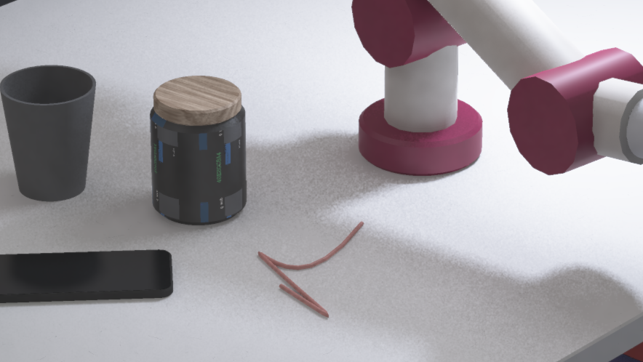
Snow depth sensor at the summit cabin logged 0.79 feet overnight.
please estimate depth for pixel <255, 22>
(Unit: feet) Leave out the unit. 11
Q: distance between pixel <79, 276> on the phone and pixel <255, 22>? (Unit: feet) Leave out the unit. 2
